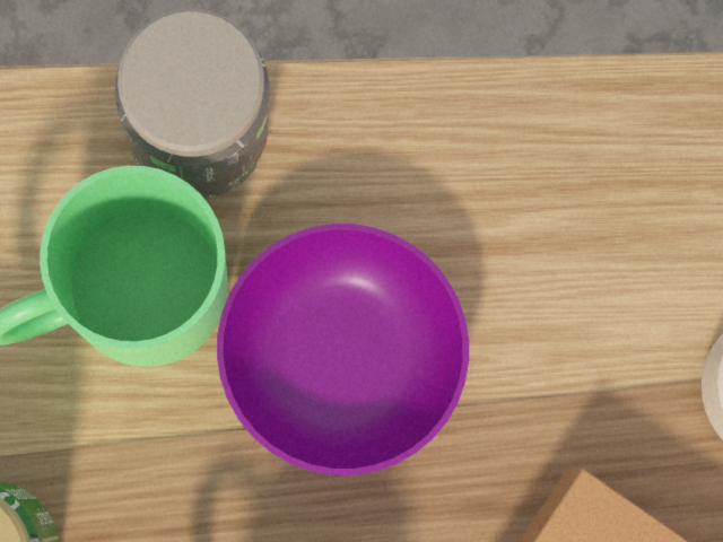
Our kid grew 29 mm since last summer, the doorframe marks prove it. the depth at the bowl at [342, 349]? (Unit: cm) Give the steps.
True size ~ 11.5 cm
Opposite edges: (217, 349), (468, 349)
Size in the image = 468 - 217 = 251 px
Focal length ~ 1610 px
Distance from the camera = focal length * true size / size in the image = 1610 * 11.5 / 251 = 73.8 cm
